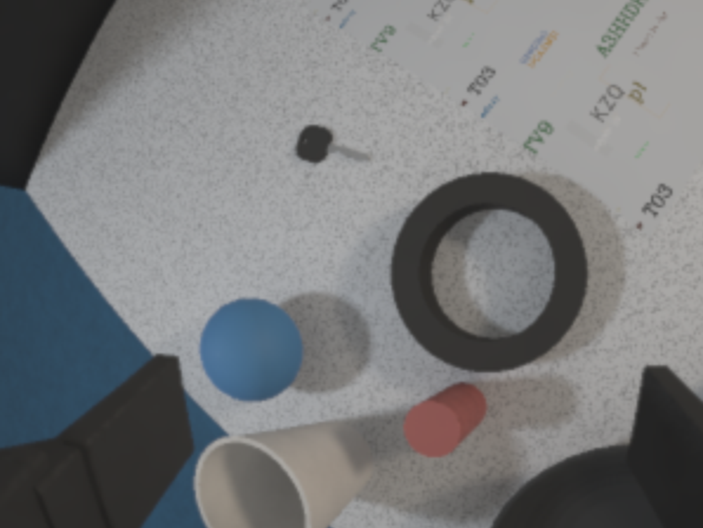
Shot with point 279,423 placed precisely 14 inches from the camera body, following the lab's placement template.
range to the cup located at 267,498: 11.8 inches.
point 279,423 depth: 14 inches.
